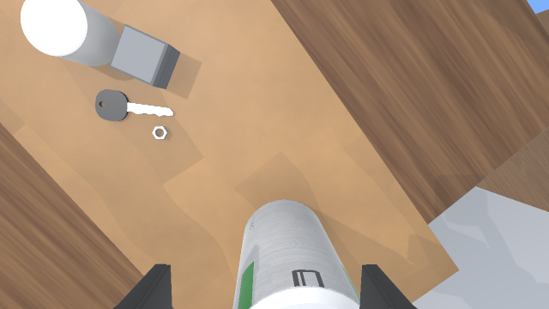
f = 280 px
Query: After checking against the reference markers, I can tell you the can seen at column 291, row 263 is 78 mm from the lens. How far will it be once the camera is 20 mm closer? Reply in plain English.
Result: That would be 58 mm.
